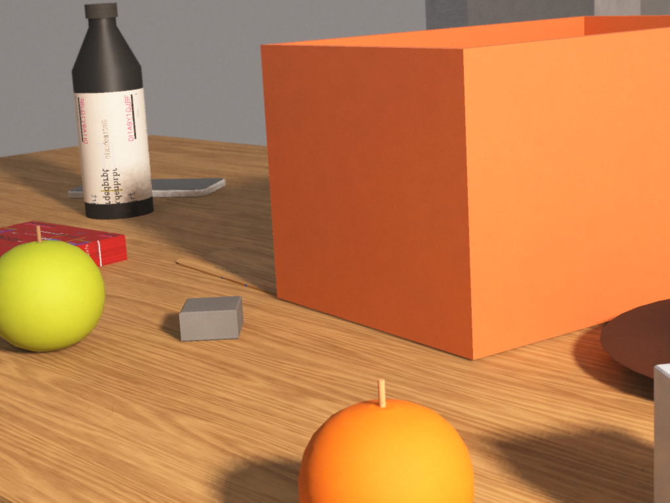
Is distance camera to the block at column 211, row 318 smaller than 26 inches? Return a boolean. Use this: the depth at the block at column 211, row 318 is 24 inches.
True

